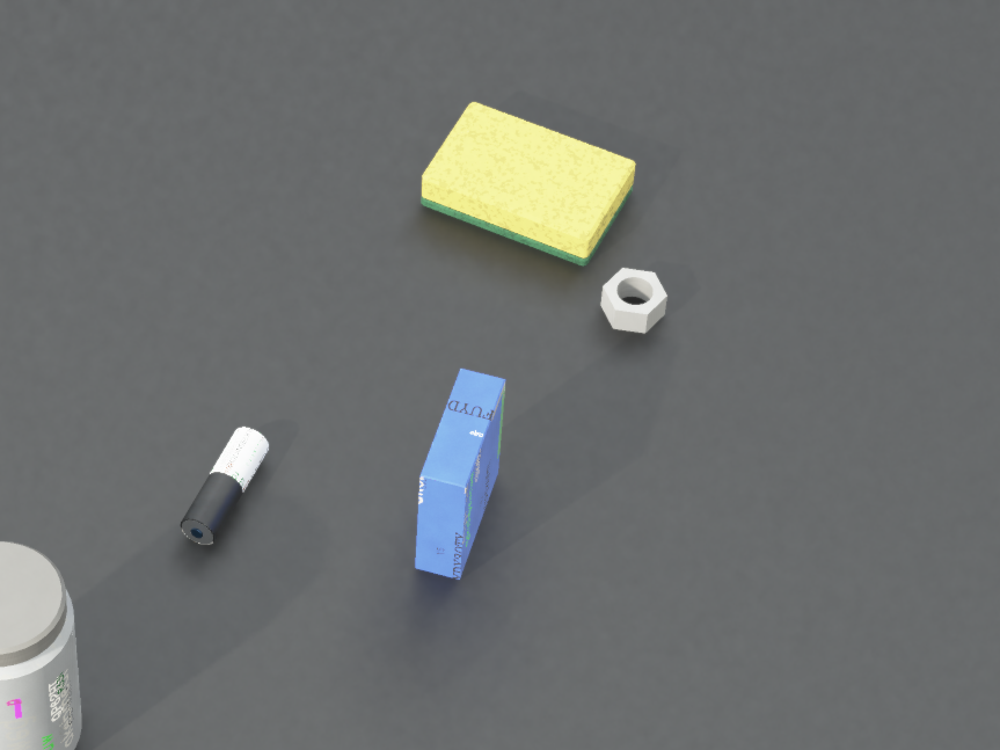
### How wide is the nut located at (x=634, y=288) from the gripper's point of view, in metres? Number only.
0.04

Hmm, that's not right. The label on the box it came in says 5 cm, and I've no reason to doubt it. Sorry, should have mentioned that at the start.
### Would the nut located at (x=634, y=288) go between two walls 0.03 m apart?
No

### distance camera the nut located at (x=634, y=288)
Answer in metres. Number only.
2.78

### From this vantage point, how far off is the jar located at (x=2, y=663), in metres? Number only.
2.39

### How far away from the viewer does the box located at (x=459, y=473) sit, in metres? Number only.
2.54

